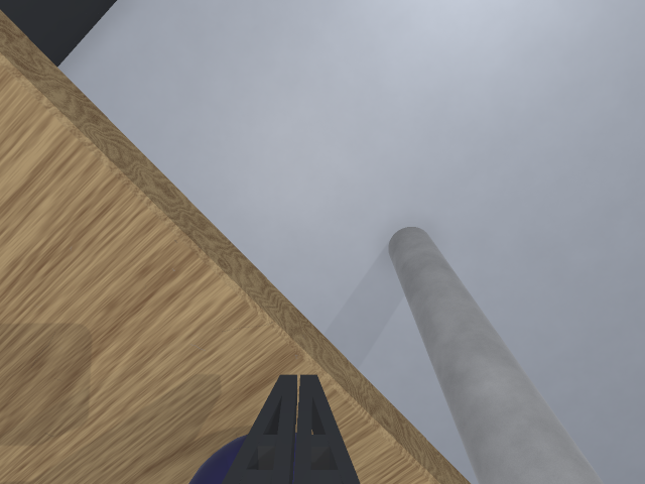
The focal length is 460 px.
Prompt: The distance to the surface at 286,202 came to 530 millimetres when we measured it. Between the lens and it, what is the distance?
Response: 530 millimetres.

